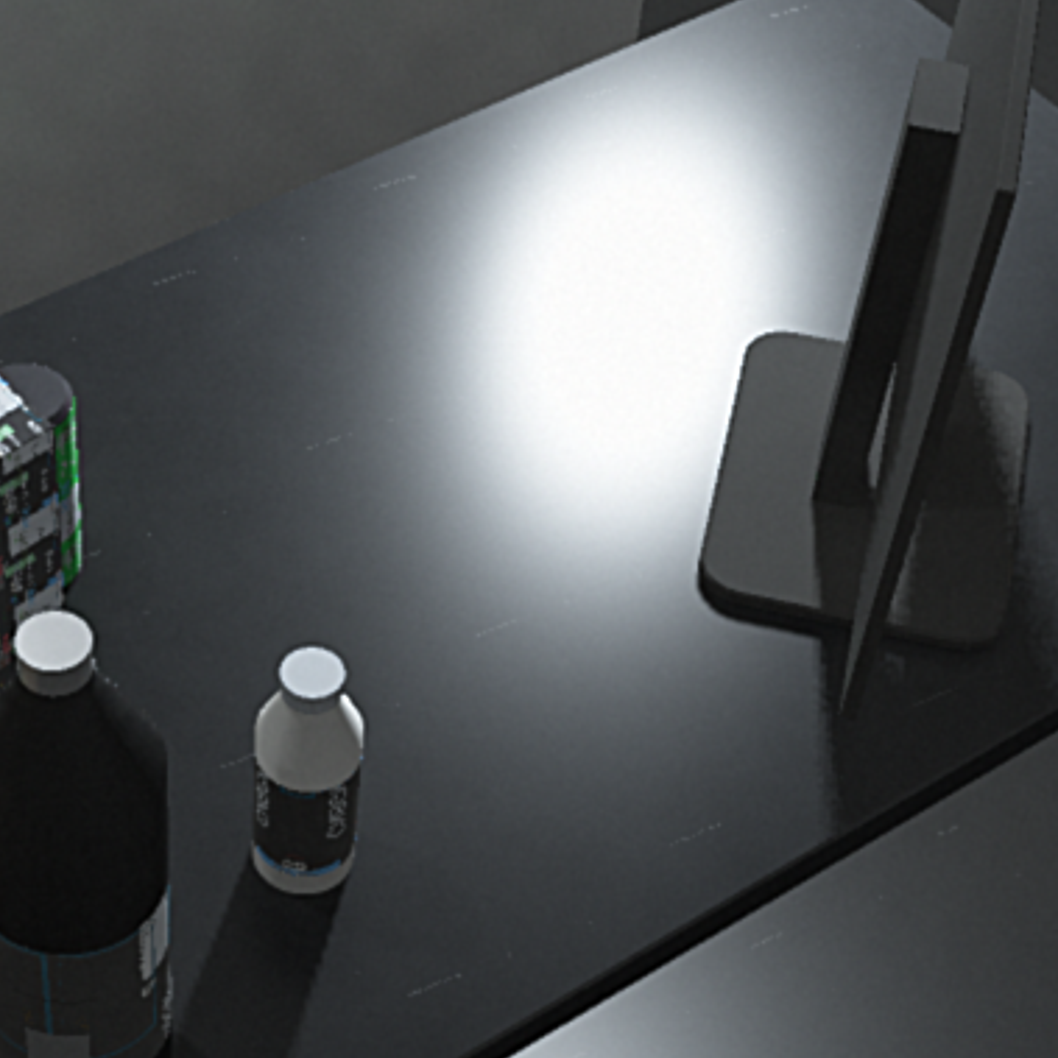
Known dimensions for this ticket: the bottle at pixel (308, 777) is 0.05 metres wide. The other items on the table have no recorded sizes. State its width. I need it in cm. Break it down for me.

Real size ~ 5.0 cm, as given
No estimate is needed, so the answer is 5.0 cm.
